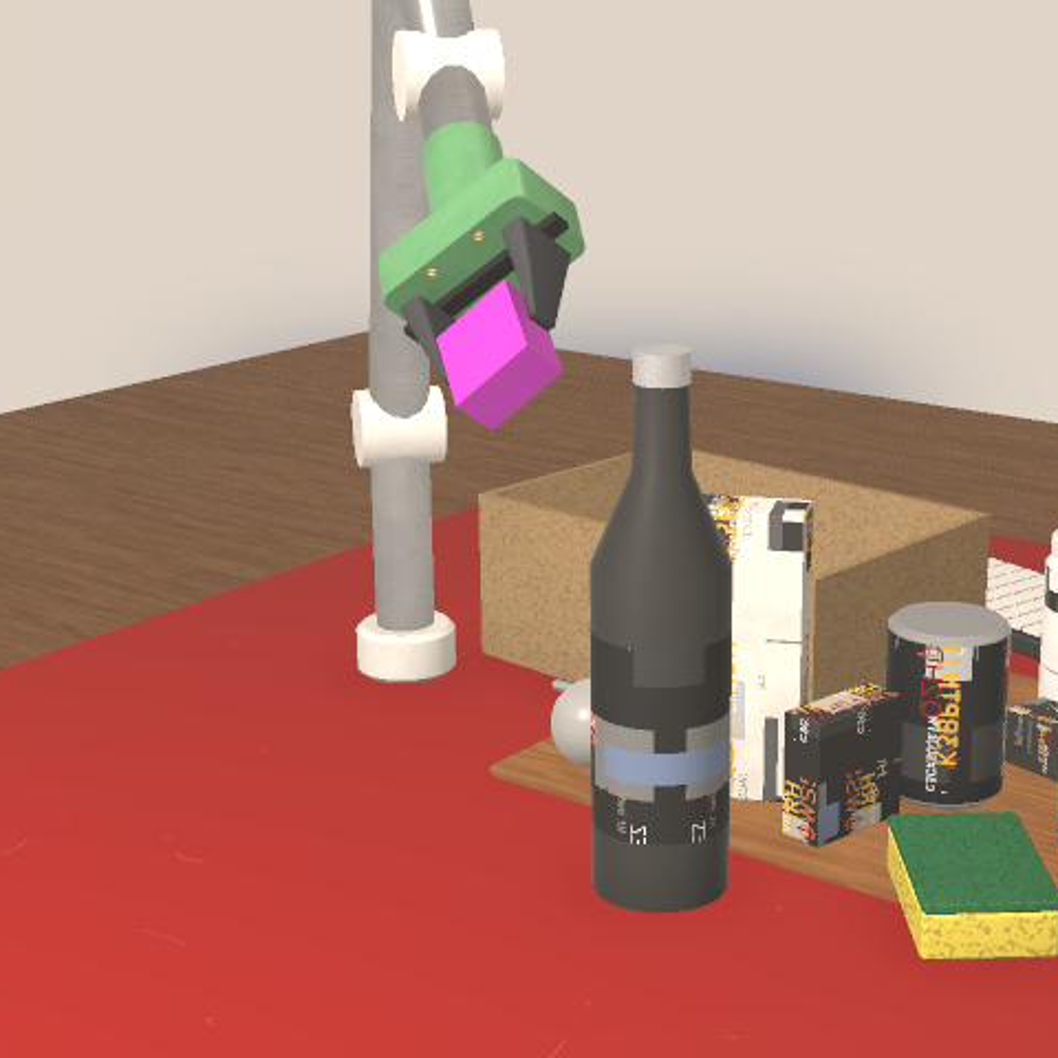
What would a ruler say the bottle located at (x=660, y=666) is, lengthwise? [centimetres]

It's 30.5 centimetres long.

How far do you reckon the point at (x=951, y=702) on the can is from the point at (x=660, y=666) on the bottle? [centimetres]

Close to 22.5 centimetres.

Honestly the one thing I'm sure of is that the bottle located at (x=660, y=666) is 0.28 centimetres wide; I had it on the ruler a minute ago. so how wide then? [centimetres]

It looks closer to 7.3 centimetres, so I'd double-check that 0.28 centimetres.

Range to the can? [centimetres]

It's 121.6 centimetres away.

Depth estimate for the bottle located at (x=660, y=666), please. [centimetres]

107 centimetres, roughly.

